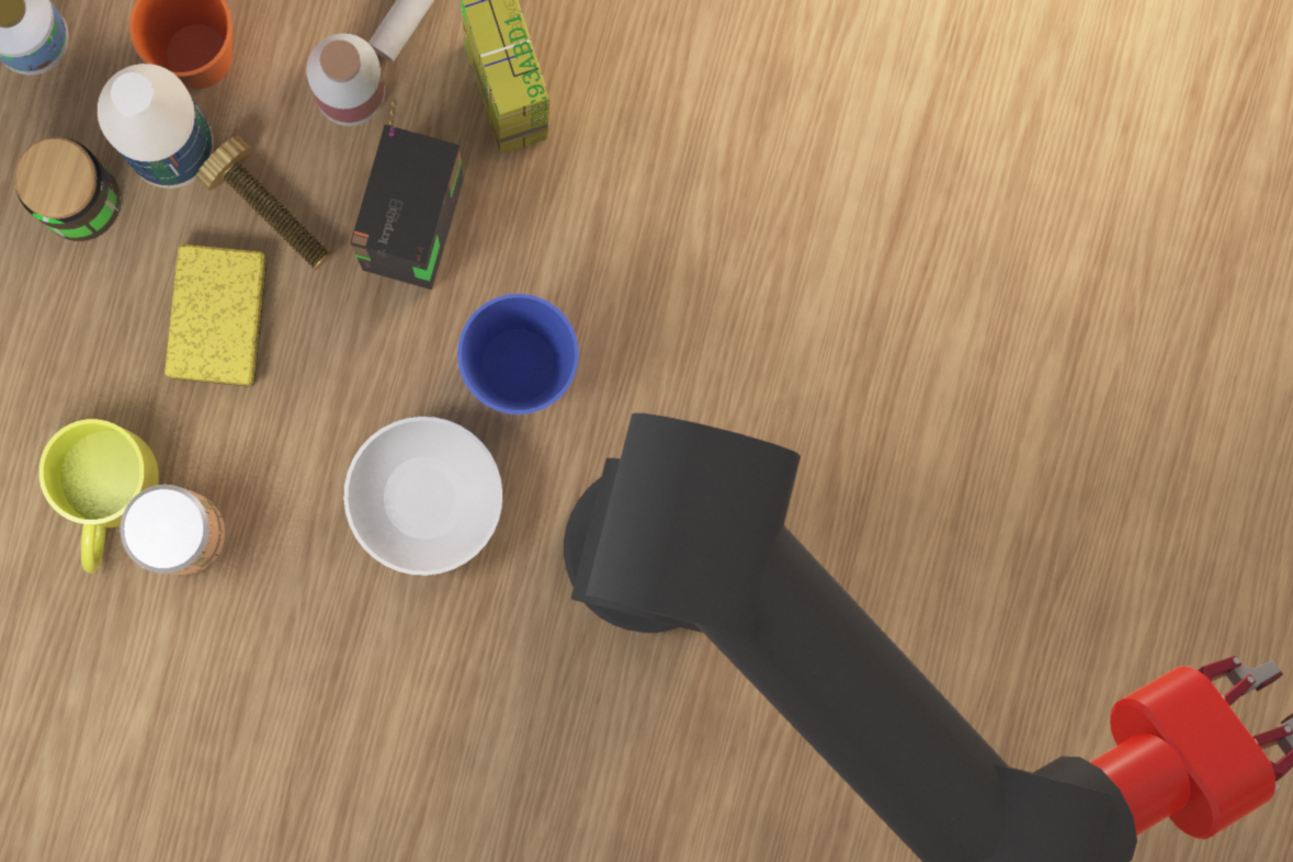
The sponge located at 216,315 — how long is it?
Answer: ~0.1 metres
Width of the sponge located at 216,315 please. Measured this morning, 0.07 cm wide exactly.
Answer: That 0.07 cm doesn't fit this picture. I'd estimate 0.07 metres.
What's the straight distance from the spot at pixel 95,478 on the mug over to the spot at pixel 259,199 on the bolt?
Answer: ~0.25 metres
